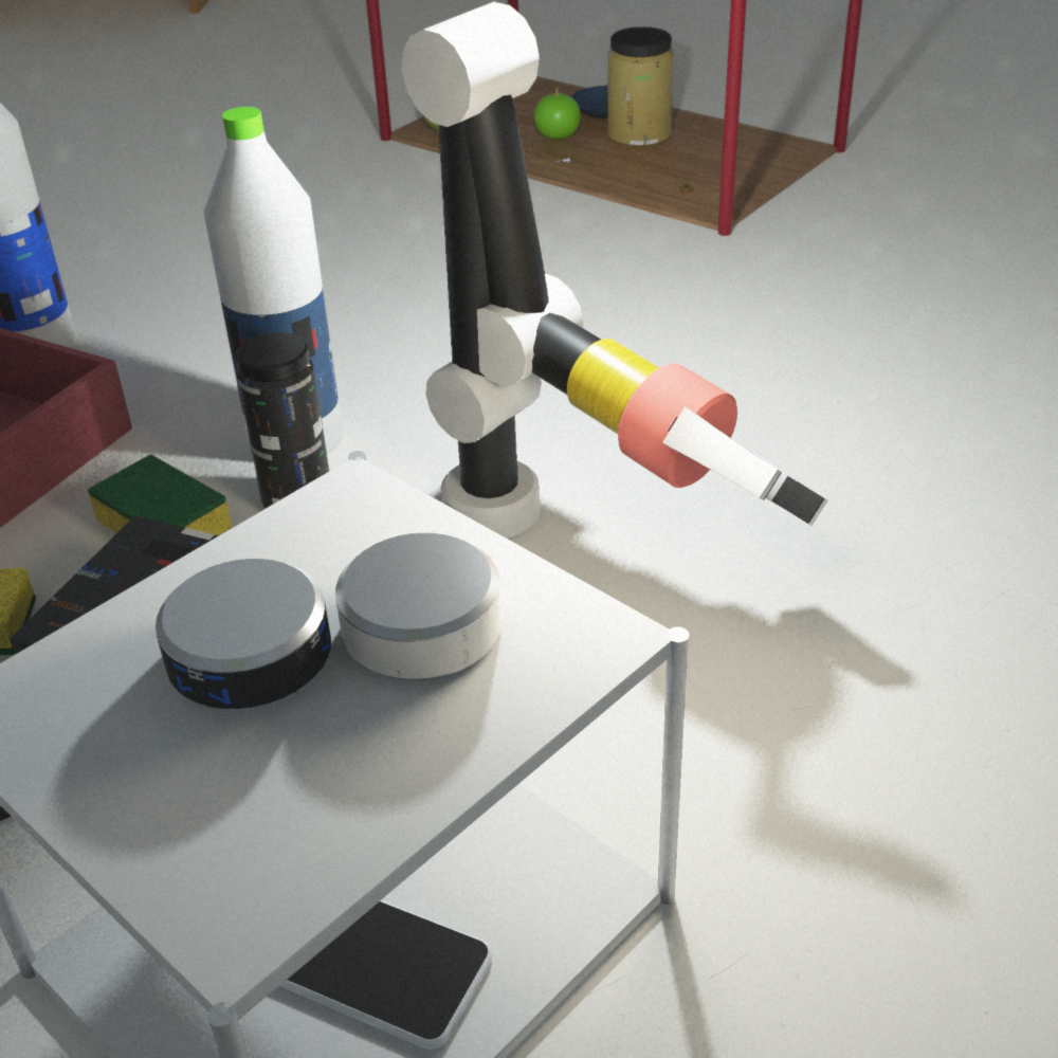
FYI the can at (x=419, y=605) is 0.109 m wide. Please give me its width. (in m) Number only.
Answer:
0.109
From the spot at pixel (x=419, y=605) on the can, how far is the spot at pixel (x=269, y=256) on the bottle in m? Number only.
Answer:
0.699
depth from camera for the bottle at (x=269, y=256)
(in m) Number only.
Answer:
1.47
